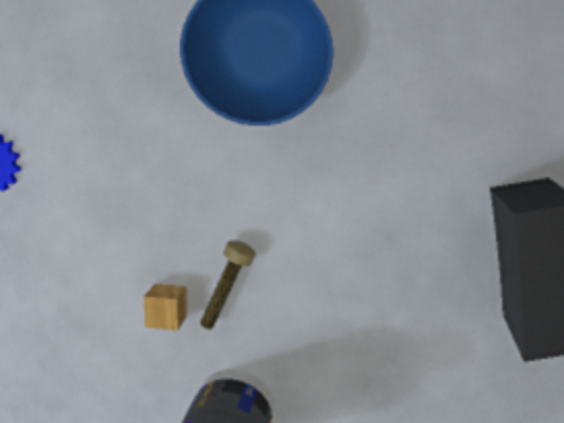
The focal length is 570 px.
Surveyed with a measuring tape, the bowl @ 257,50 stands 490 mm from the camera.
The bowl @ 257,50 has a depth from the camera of 490 mm.
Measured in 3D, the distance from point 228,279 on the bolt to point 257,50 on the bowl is 214 mm.
